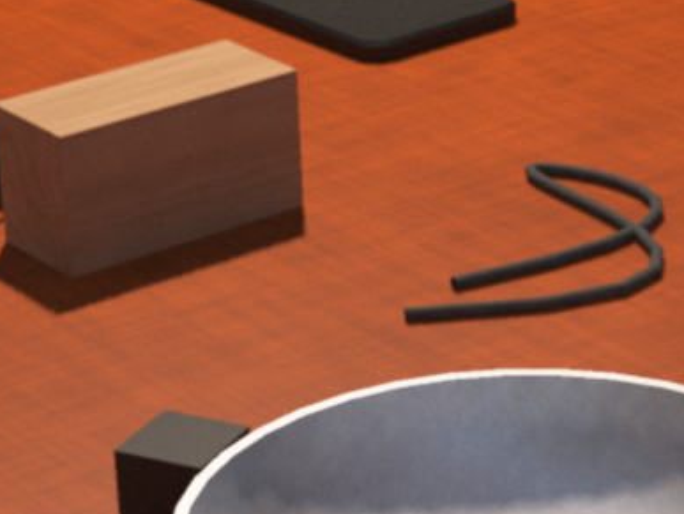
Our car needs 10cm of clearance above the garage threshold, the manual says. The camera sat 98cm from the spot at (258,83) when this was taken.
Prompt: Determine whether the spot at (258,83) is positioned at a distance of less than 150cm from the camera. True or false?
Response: True.

